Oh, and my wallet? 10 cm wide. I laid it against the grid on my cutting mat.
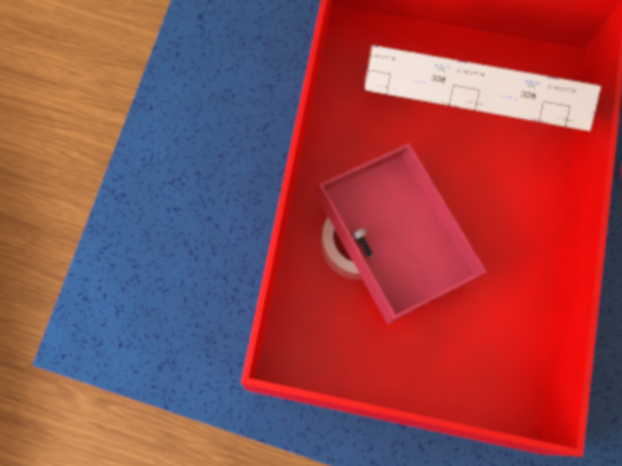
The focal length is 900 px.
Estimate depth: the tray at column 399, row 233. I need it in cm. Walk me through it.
Physical span ≈ 15.5 cm
Opposite edges: (350, 258), (446, 204)
Span in pixels = √((446 − 350)² + (258 − 204)²) = 110 px
Depth = focal length × physical span ÷ span in pixels = 900 × 15.5 ÷ 110 = 126.8 cm
